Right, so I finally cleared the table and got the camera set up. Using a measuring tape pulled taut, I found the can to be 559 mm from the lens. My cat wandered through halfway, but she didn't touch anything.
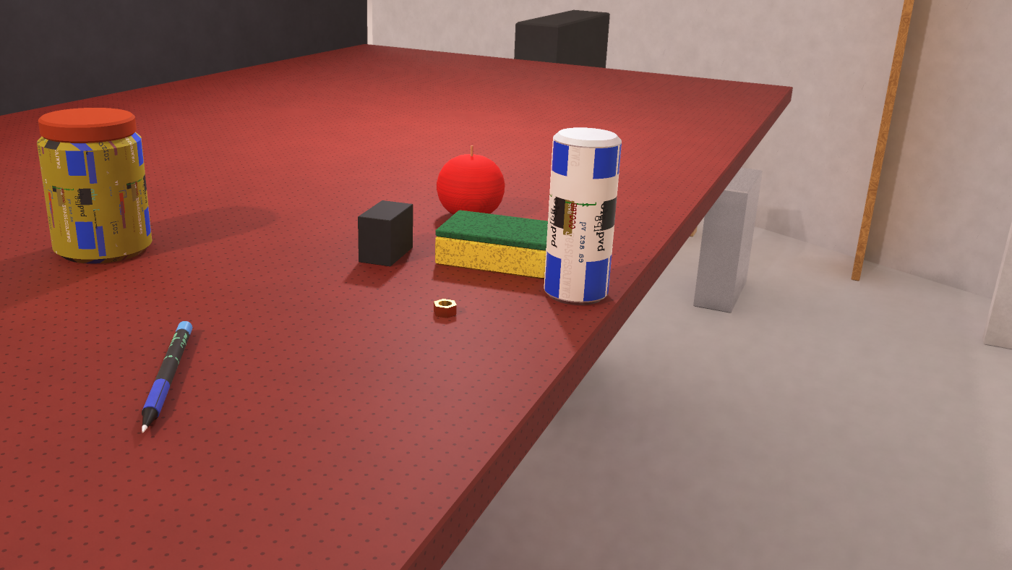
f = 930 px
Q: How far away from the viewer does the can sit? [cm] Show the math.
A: Distance from the camera: about 55.9 cm (as stated)
Answer: 55.9 cm
